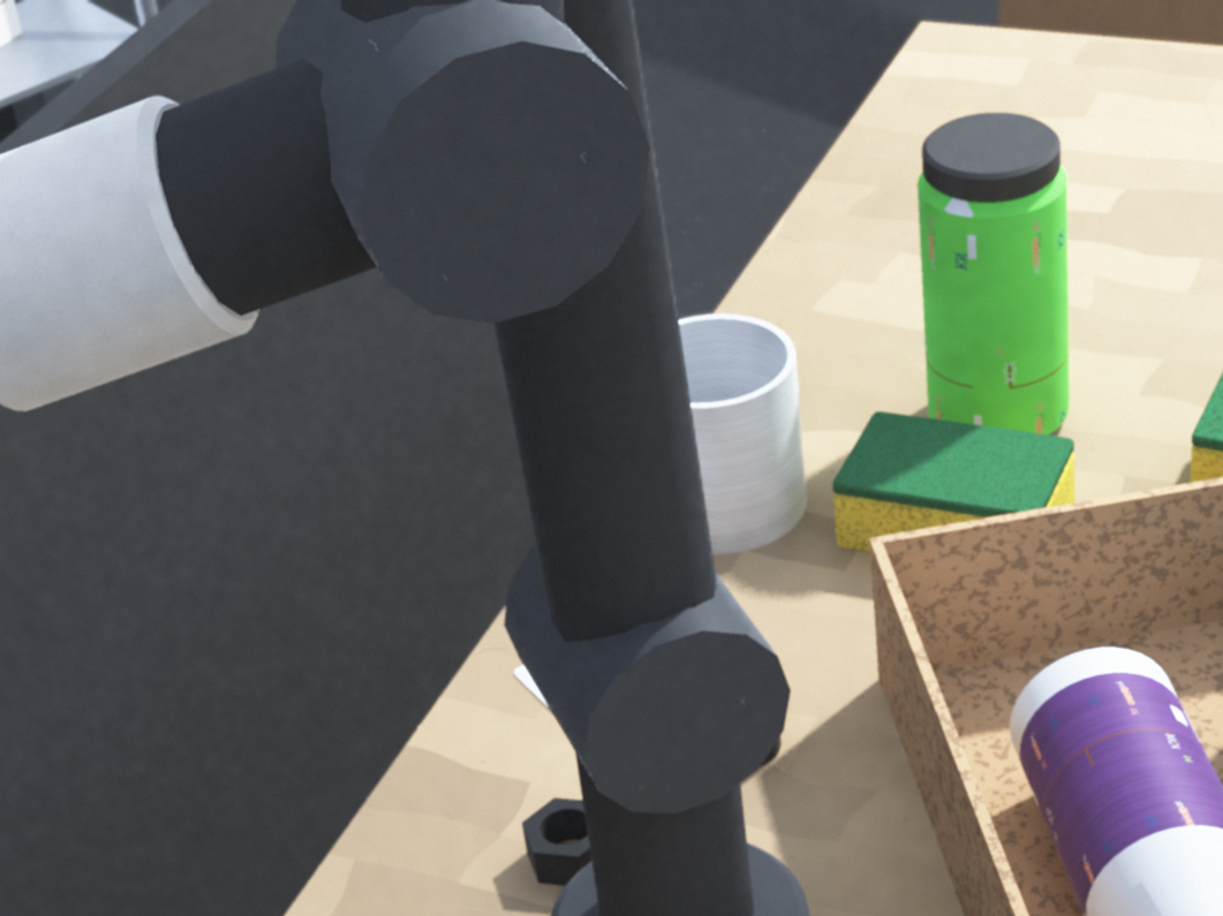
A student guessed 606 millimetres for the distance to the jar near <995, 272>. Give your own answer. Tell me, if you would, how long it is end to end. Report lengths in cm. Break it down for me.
Distance from the camera ~ 121.5 cm
Endpoints: (991, 112), (996, 426)
Size in pixels = sqrt((996 - 991)**2 + (426 - 112)**2) = 314 px
Focal length ~ 2620 px
Actual size = distance from the camera * size in pixels / focal length = 121.5 * 314 / 2620 = 14.6 cm
